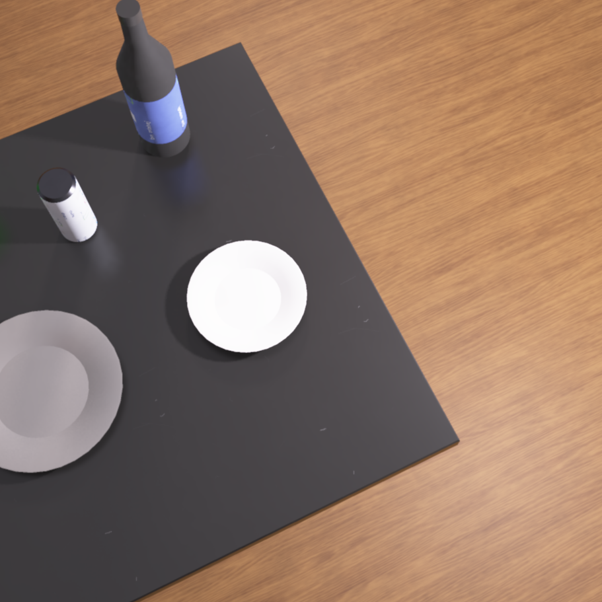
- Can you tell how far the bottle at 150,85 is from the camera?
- About 1.25 meters.
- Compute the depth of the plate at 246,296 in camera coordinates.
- About 1.34 meters.
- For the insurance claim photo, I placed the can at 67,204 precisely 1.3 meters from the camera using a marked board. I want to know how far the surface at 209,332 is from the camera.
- About 1.34 meters.
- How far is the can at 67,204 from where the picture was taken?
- 1.3 meters.
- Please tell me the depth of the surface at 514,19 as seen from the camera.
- About 2.38 meters.
